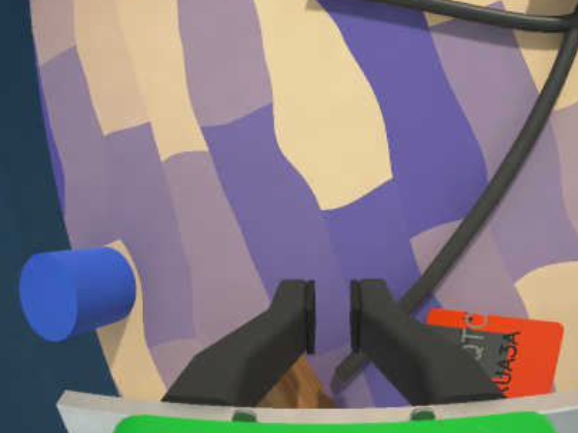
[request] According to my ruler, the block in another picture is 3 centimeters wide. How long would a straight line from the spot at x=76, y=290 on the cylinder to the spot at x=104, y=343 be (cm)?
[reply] 5.8 centimeters
